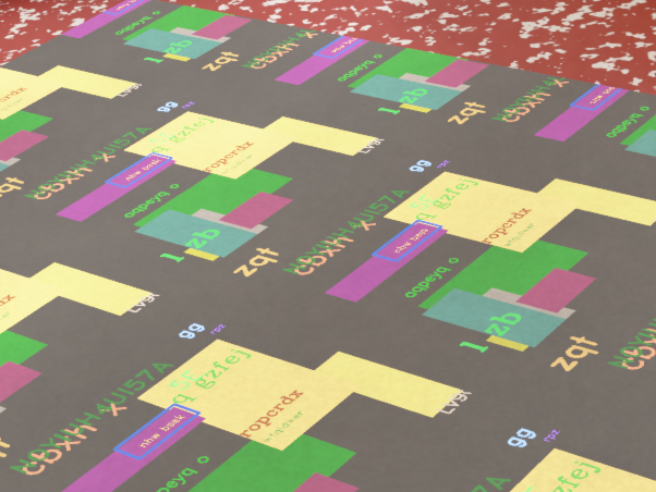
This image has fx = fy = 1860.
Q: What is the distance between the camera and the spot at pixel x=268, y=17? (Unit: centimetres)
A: ~37.5 centimeters
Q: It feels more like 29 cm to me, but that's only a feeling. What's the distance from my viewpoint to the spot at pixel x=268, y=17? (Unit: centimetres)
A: ~37.5 centimeters
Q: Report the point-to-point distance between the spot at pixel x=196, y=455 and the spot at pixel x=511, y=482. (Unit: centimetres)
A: ~3.9 centimeters
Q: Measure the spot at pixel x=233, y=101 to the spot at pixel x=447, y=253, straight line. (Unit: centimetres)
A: ~6.8 centimeters
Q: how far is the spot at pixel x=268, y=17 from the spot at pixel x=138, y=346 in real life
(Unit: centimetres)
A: ~14 centimeters
